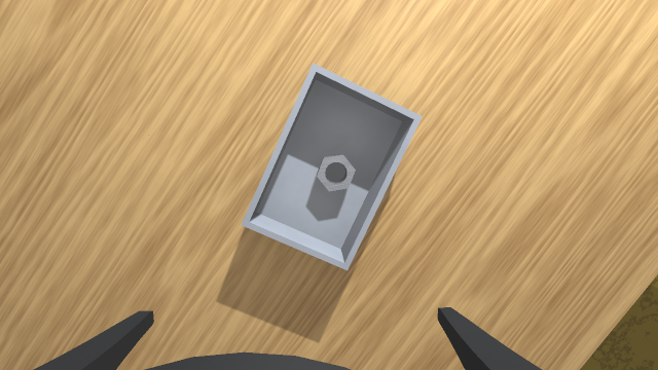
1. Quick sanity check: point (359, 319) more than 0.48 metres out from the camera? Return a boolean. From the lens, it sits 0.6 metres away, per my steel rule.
true
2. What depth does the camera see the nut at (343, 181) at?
0.53 metres
